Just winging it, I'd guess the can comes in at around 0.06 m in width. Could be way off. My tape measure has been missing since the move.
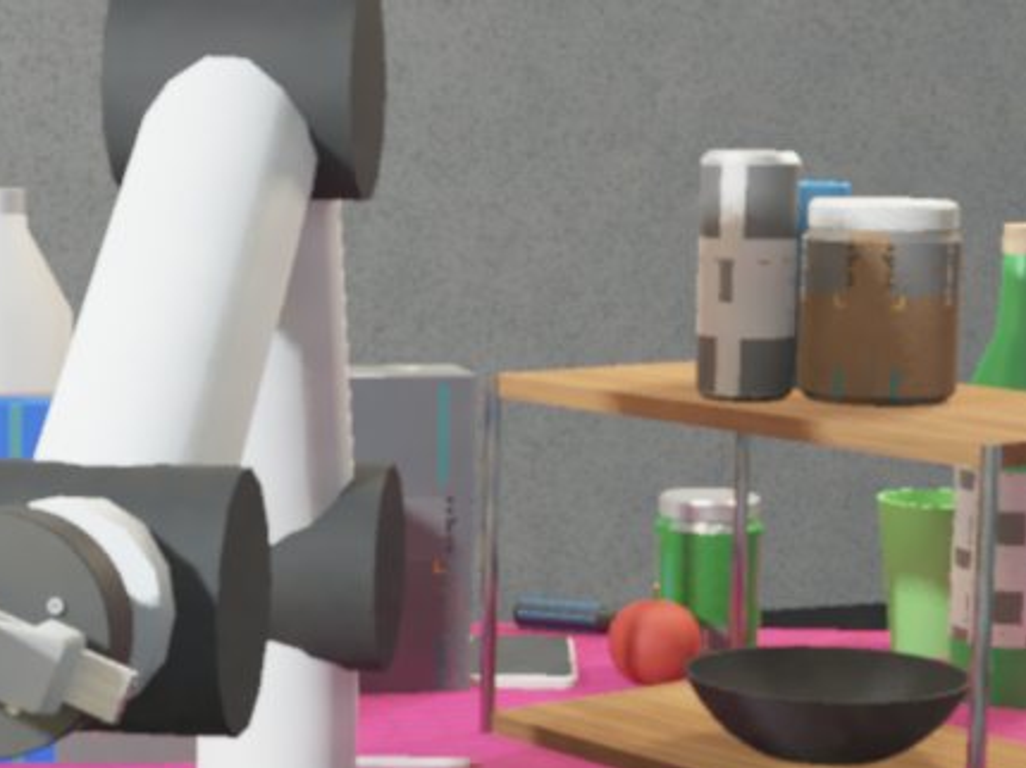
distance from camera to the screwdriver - 2.06 m.
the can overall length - 0.13 m.
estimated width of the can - 0.05 m.
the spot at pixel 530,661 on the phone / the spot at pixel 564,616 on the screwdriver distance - 0.14 m.
